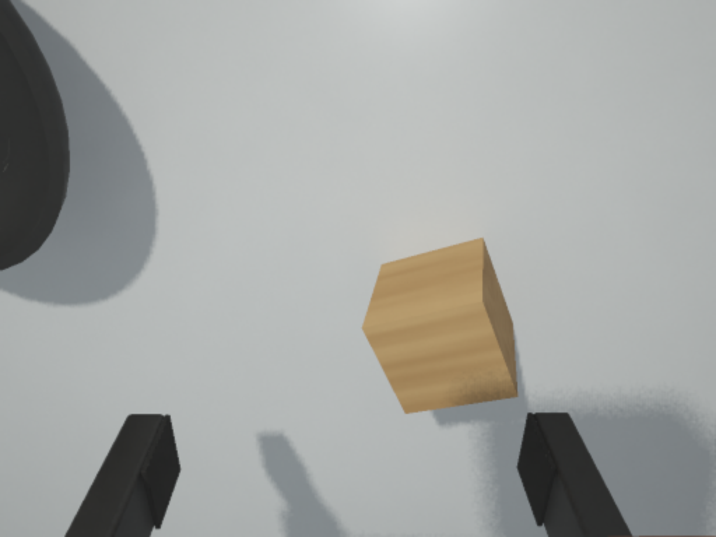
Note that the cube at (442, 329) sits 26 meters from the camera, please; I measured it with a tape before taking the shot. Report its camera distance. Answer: Roughly 0.101 meters. The 26 meters figure must have the wrong number or unit.
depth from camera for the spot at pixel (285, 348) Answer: ~0.145 meters.
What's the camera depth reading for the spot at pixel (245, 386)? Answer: ~0.156 meters.
